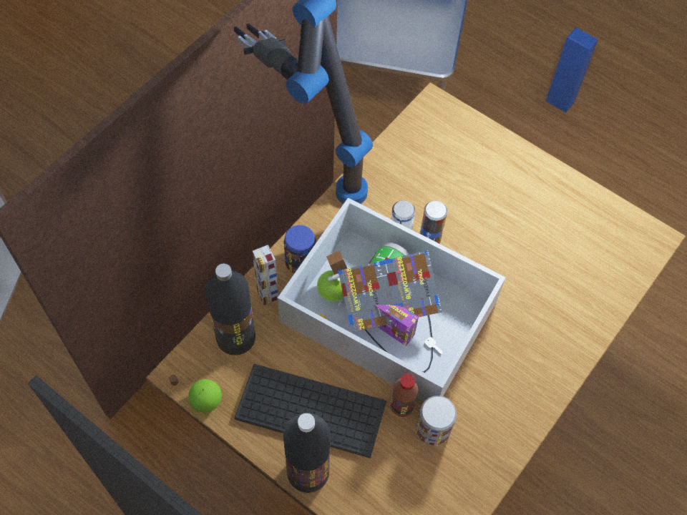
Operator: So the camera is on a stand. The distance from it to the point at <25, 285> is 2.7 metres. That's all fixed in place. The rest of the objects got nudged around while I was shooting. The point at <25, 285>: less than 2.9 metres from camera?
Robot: Yes.
